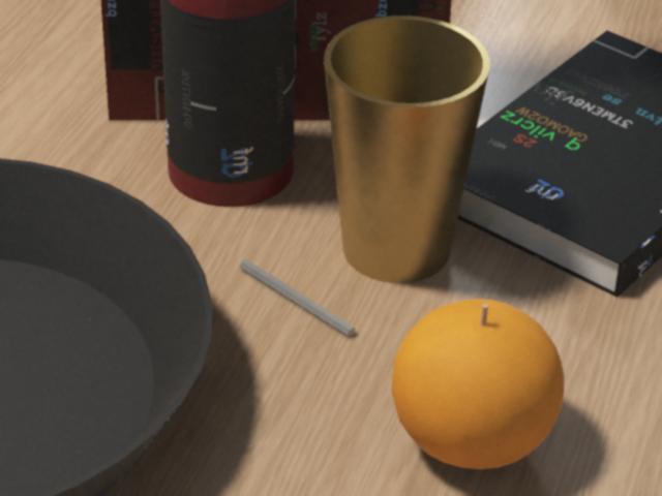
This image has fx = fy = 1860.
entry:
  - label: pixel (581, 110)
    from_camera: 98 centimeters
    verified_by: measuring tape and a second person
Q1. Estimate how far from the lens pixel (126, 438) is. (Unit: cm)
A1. Approximately 80.7 centimeters.

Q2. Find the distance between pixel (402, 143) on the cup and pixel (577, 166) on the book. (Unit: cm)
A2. Approximately 14.1 centimeters.

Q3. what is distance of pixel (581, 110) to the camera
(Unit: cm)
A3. 98 centimeters.

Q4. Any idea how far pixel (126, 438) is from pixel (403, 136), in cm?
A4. Approximately 18.2 centimeters.

